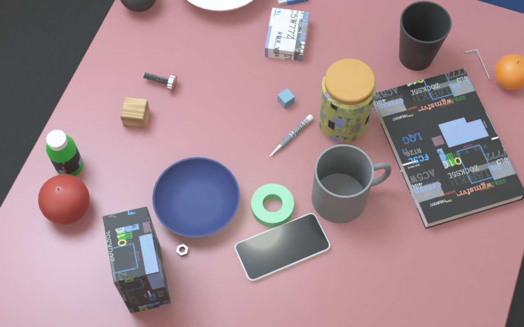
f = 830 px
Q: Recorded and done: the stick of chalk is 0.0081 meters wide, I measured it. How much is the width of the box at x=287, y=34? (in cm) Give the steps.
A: Depth ~ 145.2 cm
Endpoints: (267, 31), (306, 37)
Size in pixels = sqrt((306 - 267)**2 + (37 - 31)**2) = 39 px
Physical size = depth * size in pixels / focal length = 145.2 * 39 / 830 = 6.8 cm
